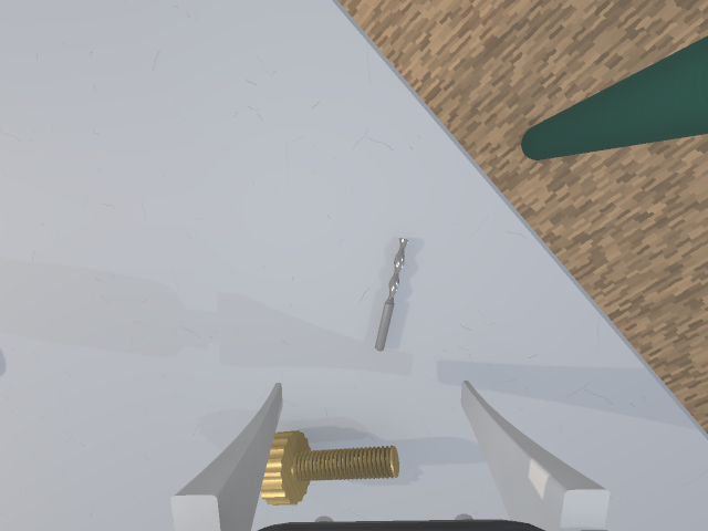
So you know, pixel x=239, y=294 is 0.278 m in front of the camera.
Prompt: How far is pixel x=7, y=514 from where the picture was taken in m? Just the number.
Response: 0.452

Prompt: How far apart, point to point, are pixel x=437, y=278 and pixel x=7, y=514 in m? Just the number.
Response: 0.656

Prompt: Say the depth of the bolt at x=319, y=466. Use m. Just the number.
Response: 0.261

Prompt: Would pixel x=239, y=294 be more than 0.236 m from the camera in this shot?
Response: yep

